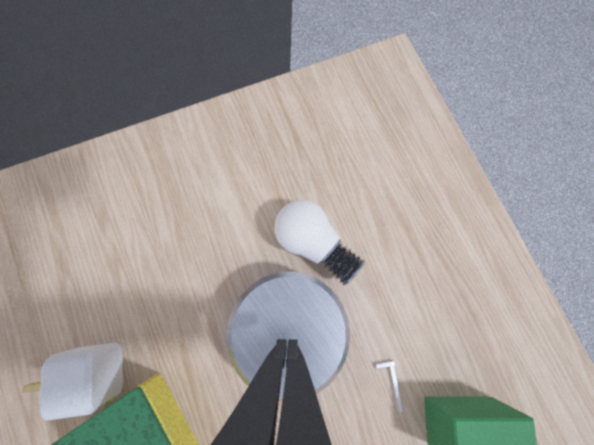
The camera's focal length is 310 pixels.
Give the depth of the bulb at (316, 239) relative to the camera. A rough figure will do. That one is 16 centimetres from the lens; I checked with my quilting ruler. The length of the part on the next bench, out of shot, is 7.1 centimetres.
16 centimetres.
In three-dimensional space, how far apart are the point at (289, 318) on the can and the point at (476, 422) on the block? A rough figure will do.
Roughly 10 centimetres.
